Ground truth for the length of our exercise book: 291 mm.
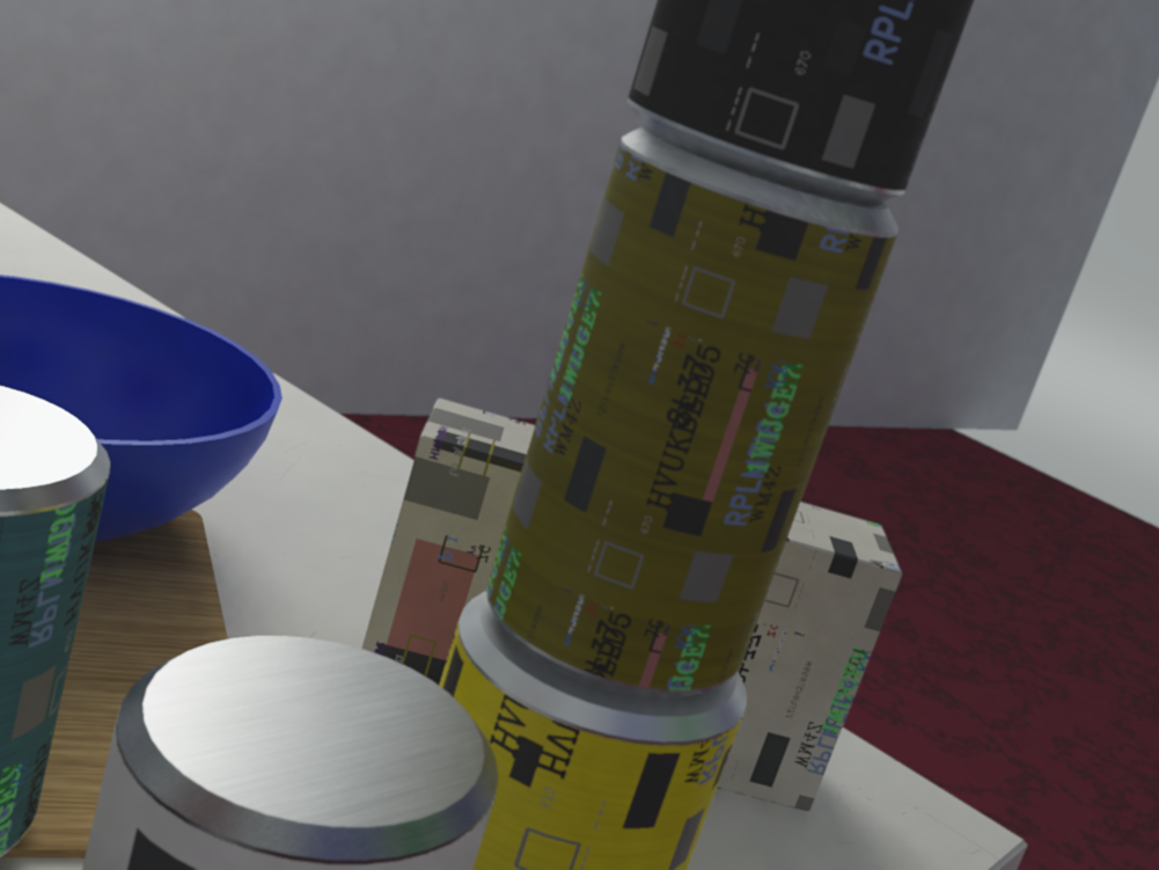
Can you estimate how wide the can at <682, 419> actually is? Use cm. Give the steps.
Distance from the camera: about 32.8 cm
Edge pixels: (547, 385), (811, 468)
Size in the image = sqrt((811 - 547)^2 + (468 - 385)^2) = 277 px
Focal length: about 1440 px
Real size = distance from the camera * size in the image / focal length = 32.8 * 277 / 1440 = 6.3 cm
